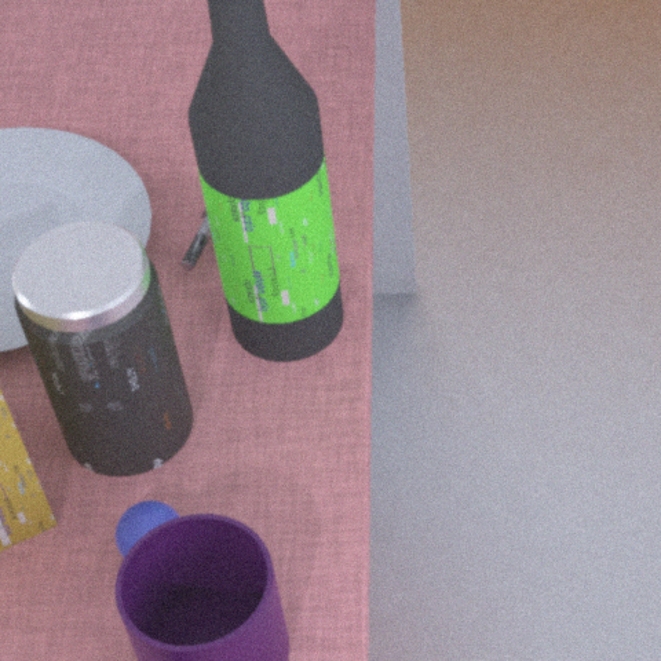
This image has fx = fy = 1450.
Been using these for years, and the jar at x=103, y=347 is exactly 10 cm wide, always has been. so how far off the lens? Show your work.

Physical size = 10.0 cm (given)
Opposite edges: (38, 370), (169, 327)
Size in pixels = √((169 - 38)² + (370 - 327)²) = 138 px
Depth = focal length × physical size / size in pixels = 1450 × 10.0 / 138 = 105.1 cm
